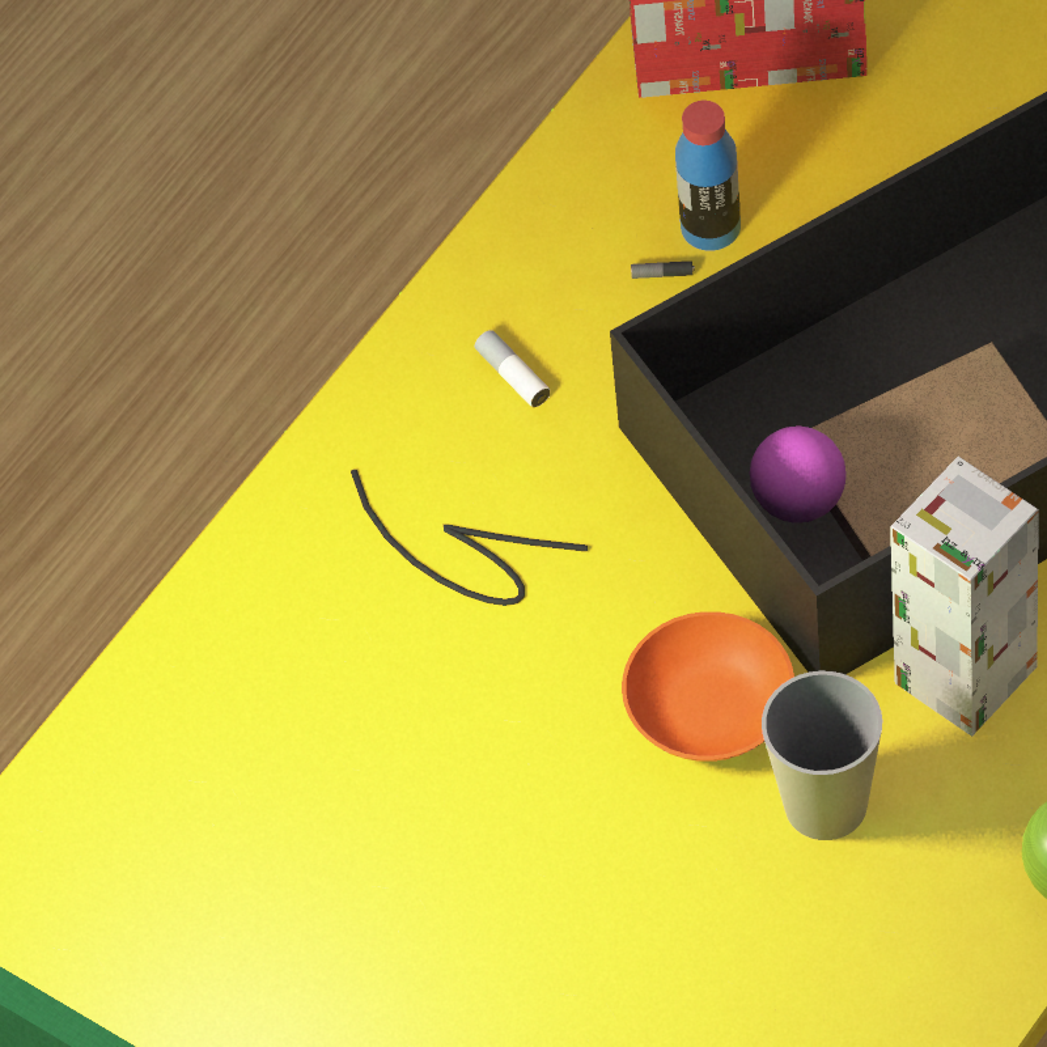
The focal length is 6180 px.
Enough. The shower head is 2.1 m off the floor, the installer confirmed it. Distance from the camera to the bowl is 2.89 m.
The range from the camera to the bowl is 2.89 m.
